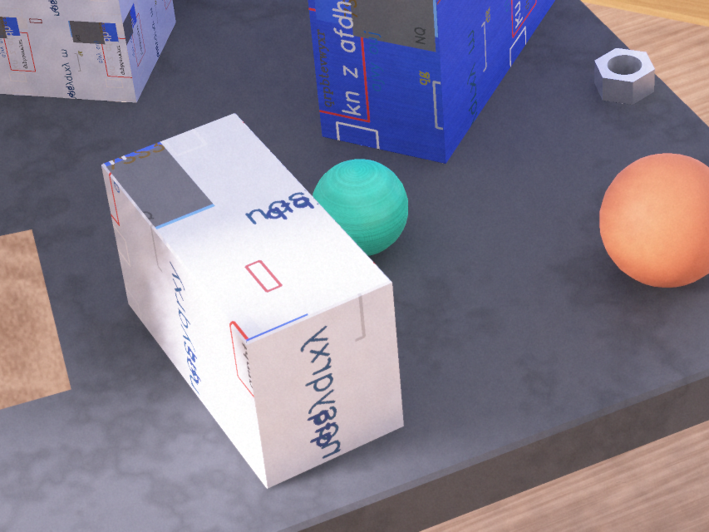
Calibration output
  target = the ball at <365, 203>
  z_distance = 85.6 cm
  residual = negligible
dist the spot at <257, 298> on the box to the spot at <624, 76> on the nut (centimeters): 28
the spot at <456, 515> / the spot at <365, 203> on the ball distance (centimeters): 14.3
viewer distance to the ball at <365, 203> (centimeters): 85.6
